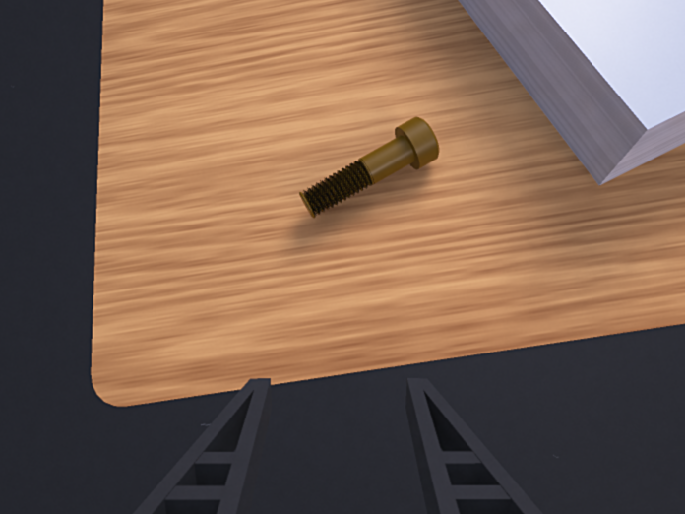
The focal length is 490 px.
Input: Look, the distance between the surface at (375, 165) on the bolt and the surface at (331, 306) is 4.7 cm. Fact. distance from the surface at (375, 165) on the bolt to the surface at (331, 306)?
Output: 4.7 cm
